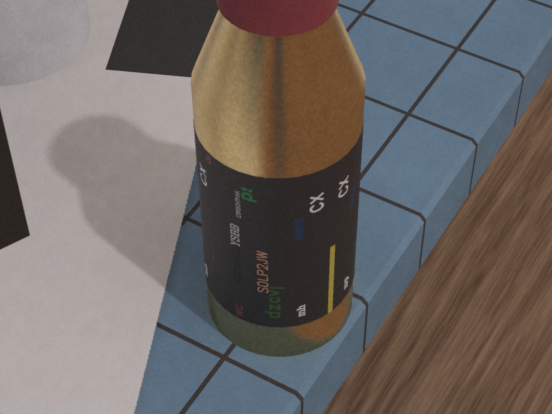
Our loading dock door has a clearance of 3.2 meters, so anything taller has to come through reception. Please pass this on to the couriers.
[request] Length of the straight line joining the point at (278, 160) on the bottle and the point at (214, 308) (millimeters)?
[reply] About 80 mm.
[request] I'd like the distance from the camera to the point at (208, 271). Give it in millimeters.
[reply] About 374 mm.
